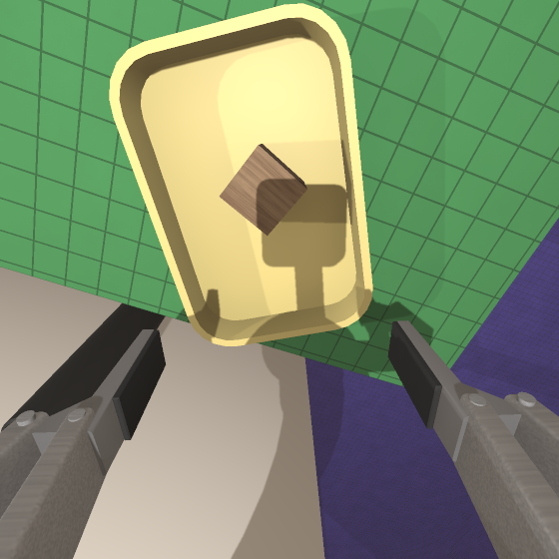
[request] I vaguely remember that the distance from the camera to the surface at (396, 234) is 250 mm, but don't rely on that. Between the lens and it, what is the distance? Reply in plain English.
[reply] The z-distance from the camera to the surface at (396, 234) is 304 mm.
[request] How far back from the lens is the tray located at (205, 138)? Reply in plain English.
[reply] The z-distance from the camera to the tray located at (205, 138) is 269 mm.
